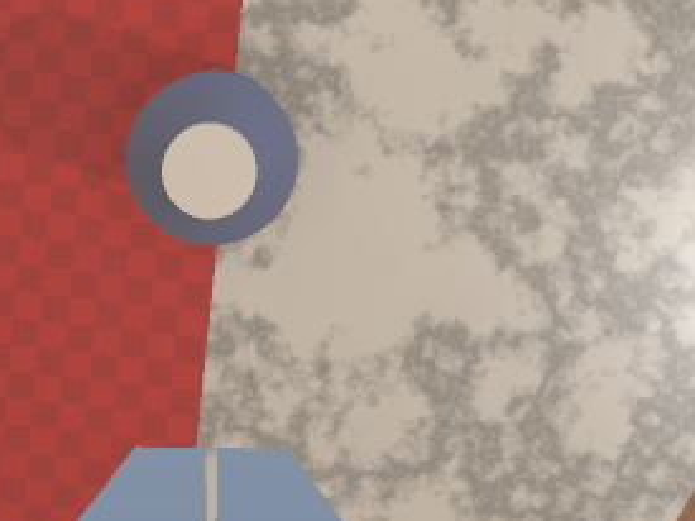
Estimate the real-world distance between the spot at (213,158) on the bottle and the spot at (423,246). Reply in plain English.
Straight-line distance, the spot at (213,158) on the bottle to the spot at (423,246): 18.2 centimeters.
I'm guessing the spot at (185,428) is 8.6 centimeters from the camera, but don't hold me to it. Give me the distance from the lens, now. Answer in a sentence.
The z-distance from the camera to the spot at (185,428) is 54.1 centimeters.
